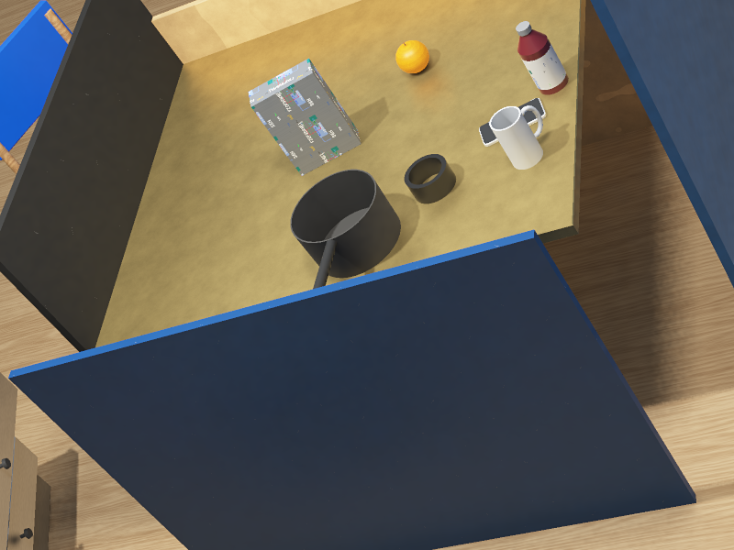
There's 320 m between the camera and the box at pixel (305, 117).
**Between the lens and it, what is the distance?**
It looks closer to 323cm, so I'd double-check that 320 m.

